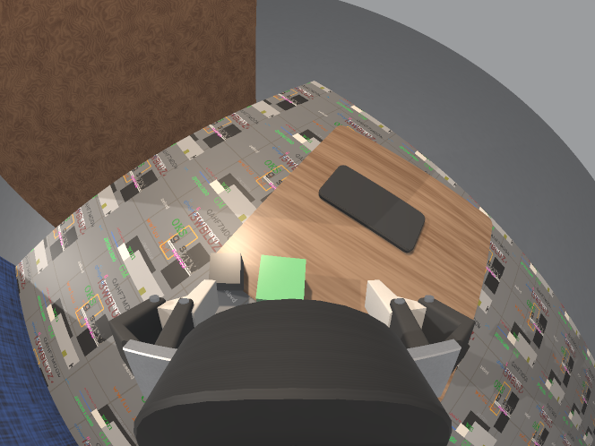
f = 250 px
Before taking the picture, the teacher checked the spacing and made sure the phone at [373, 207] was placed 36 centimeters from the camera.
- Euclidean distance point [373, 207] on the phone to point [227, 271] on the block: 22.6 centimeters.
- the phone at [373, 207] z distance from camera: 36 centimeters.
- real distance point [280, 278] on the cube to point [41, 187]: 69 centimeters.
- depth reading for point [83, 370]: 20.6 centimeters.
